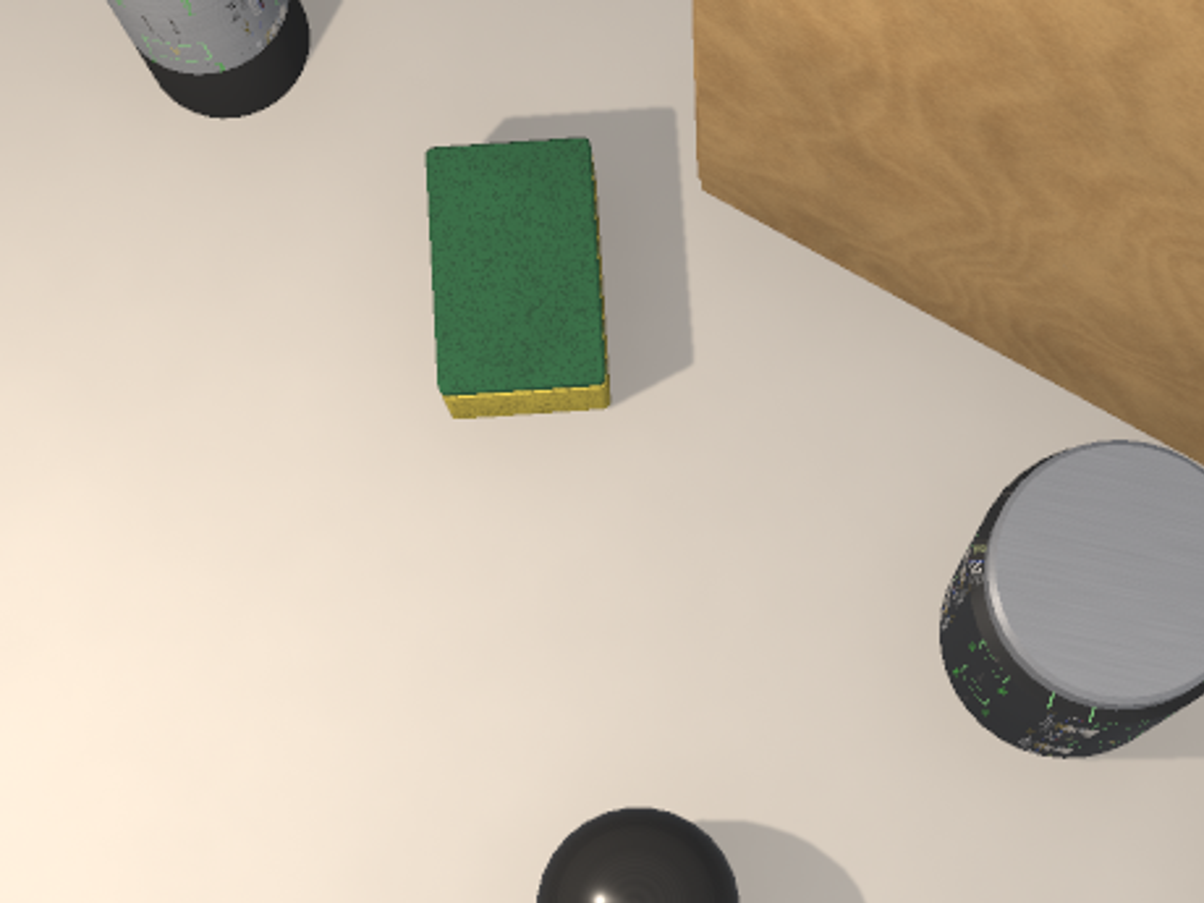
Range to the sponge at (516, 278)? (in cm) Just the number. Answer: 76.9
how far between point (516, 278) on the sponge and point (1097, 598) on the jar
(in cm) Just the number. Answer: 23.7
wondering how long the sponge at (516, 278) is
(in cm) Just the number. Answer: 9.3
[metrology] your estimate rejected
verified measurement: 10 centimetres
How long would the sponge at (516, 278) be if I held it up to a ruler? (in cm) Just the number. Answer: 10
